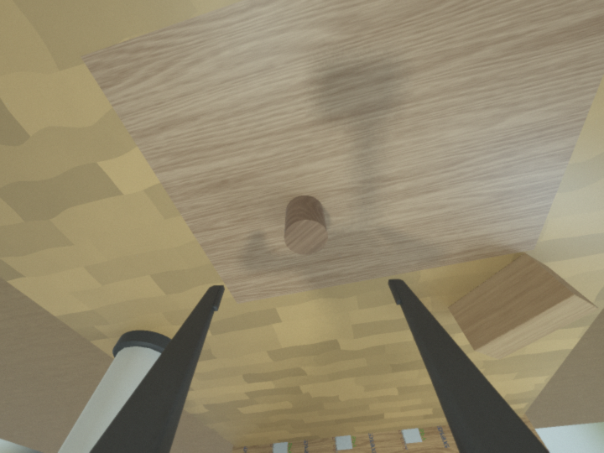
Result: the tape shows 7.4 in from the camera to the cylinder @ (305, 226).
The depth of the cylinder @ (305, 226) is 7.4 in.
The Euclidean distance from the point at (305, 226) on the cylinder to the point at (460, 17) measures 6.5 in.
